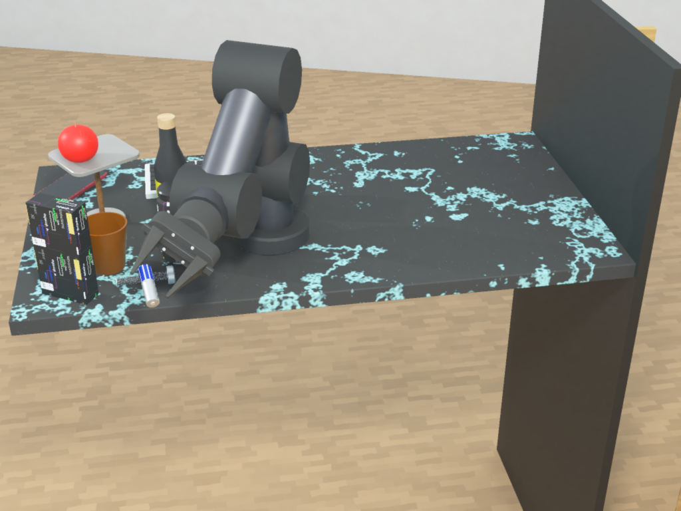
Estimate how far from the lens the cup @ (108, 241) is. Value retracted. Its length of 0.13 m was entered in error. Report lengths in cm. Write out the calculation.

Physical size ≈ 10.8 cm
Edge pixels: (106, 212), (114, 272)
Apparent size = √((114 - 106)² + (272 - 212)²) = 61 px
Focal length ≈ 1020 px
Depth = focal length · physical size / apparent size = 1020 · 10.8 / 61 = 180.6 cm
